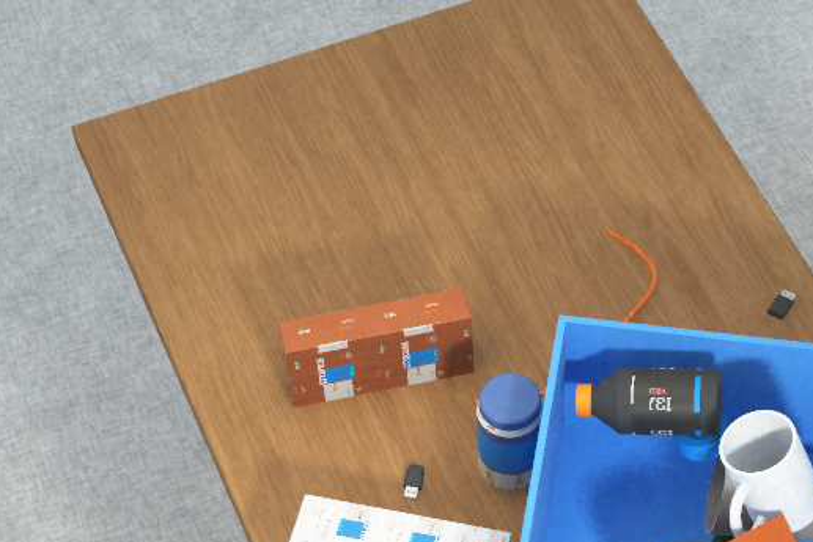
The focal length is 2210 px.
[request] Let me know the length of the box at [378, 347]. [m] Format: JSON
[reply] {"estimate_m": 0.18}
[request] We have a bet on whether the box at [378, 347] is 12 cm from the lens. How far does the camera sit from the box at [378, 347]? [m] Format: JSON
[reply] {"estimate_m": 2.13}
